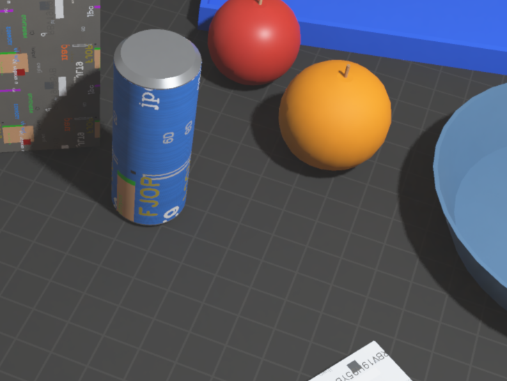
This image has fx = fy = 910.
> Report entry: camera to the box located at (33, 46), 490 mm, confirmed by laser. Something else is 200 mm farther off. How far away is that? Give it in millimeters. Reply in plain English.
That comes to 690 mm.
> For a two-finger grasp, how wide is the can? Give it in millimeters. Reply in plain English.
The can measures 42 mm across.
